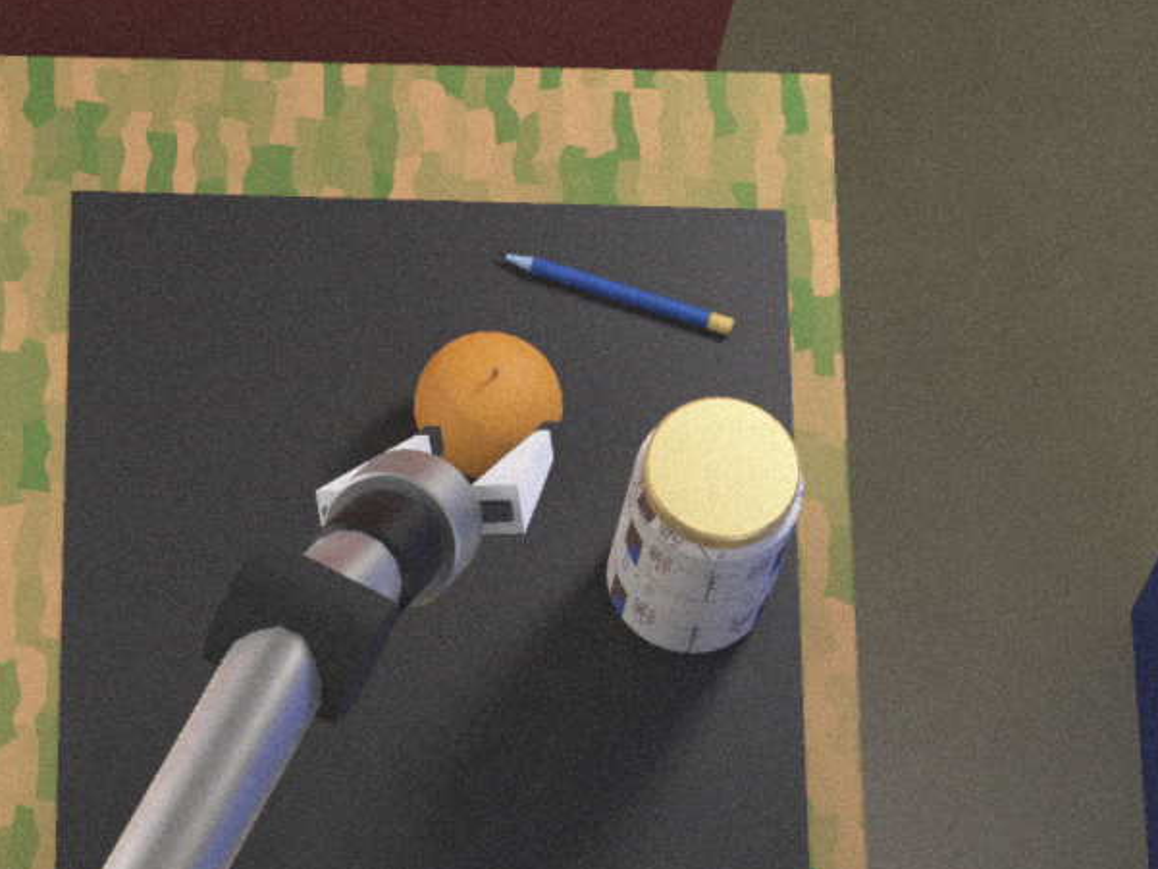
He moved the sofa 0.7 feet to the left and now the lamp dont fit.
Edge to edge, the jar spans 0.3 feet.
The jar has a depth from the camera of 8.9 feet.
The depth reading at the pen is 9.6 feet.
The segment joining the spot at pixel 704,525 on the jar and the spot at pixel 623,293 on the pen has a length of 0.8 feet.
